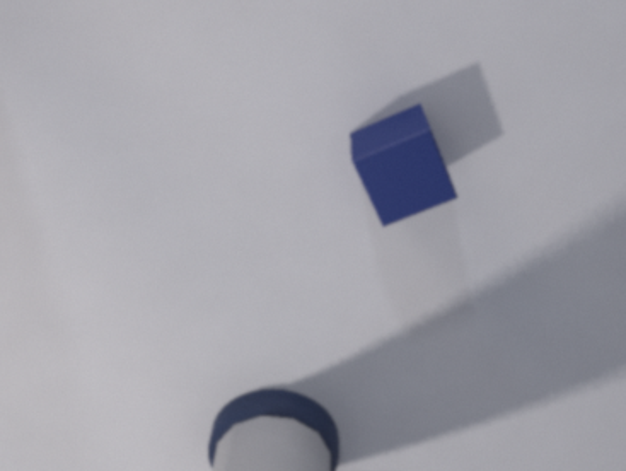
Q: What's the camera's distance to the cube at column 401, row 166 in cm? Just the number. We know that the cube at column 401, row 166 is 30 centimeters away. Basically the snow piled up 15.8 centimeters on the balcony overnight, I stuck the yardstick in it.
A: 30
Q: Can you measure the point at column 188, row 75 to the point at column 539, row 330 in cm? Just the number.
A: 23.9
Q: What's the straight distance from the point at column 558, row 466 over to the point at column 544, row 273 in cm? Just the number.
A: 14.9
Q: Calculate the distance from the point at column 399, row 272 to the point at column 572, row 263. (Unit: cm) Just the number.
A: 9.3
